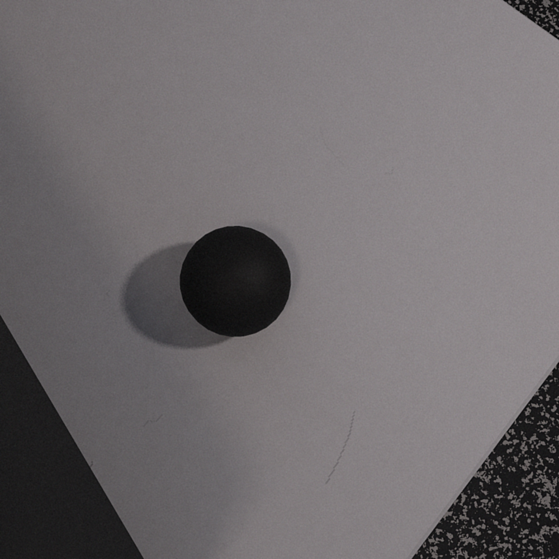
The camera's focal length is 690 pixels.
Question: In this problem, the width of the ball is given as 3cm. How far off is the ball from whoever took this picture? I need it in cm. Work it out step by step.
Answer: Actual size = 3.0 cm, as given
Endpoints: (180, 281), (290, 281)
Size in the image = 290 - 180 = 110 px
Depth = focal length * actual size / size in the image = 690 * 3.0 / 110 = 18.8 cm
